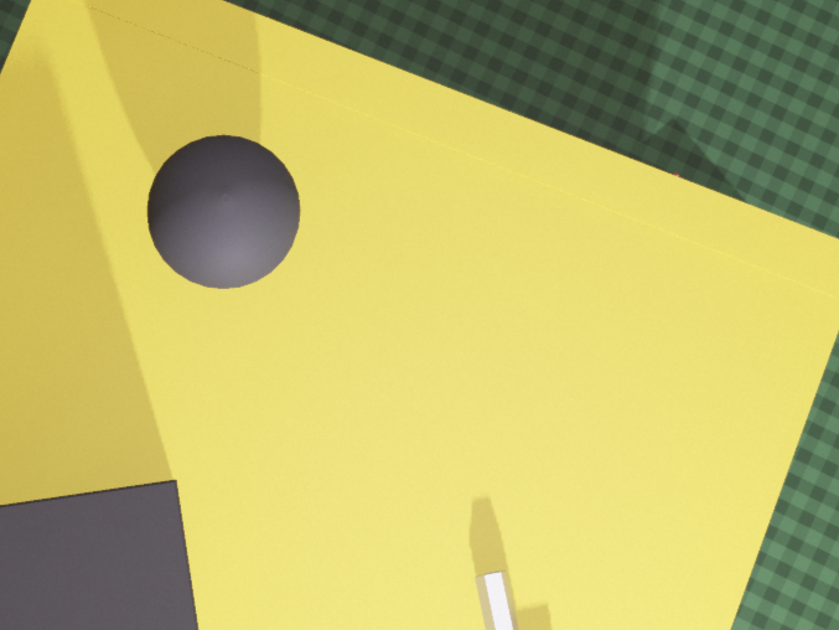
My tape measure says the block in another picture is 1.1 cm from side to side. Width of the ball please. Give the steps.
Distance ≈ 66.7 cm
Opposite edges: (169, 157), (277, 265)
Size in pixels = √((277 − 169)² + (265 − 157)²) = 153 px
Focal length ≈ 2360 px
Actual size = distance × size in pixels ÷ focal length = 66.7 × 153 ÷ 2360 = 4.3 cm
